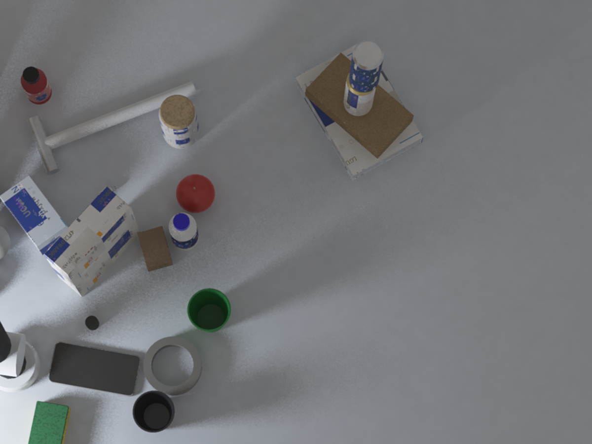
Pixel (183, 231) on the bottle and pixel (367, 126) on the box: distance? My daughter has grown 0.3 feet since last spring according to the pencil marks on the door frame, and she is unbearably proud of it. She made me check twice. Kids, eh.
A straight line from pixel (183, 231) on the bottle to pixel (367, 126) on the box would be 1.3 feet long.

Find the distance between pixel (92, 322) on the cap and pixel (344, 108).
Going straight from pixel (92, 322) on the cap to pixel (344, 108) covers 2 feet.

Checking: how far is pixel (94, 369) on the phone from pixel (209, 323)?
The vector from pixel (94, 369) on the phone to pixel (209, 323) has a length of 0.7 feet.

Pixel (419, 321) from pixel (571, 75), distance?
In the real scene, pixel (419, 321) and pixel (571, 75) are separated by 1.8 feet, point to point.

